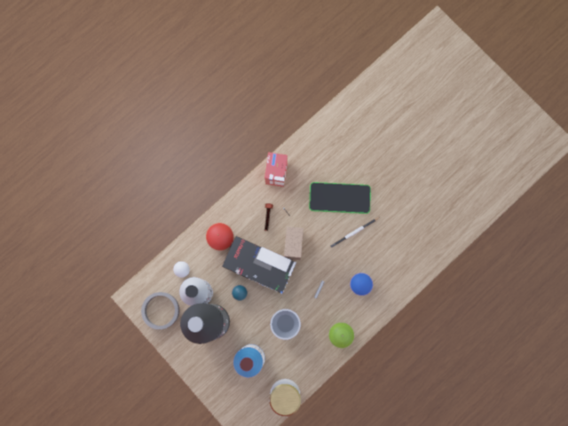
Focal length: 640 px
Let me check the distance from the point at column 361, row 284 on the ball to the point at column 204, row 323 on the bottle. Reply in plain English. It's about 0.43 m.
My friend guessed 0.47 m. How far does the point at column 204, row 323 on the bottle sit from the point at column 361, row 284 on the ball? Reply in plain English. approx 0.43 m
